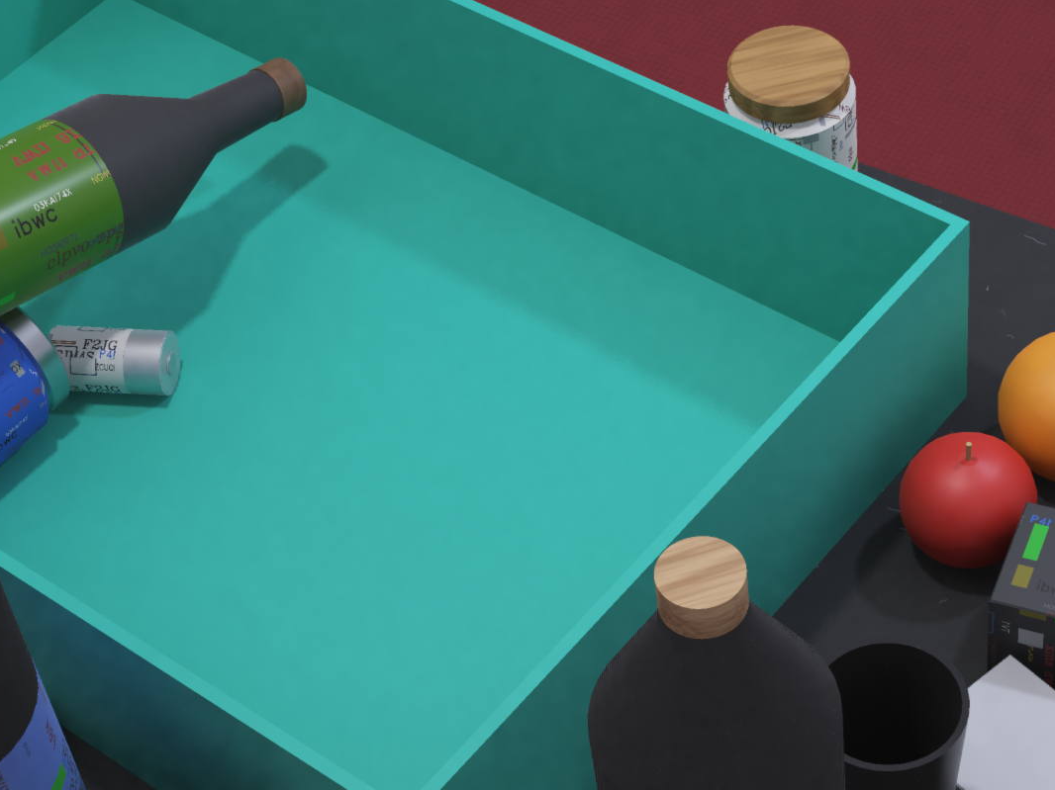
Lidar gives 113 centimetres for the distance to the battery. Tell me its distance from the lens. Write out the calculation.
Depth = 113.0 cm (given)
So the depth is 113.0 cm.
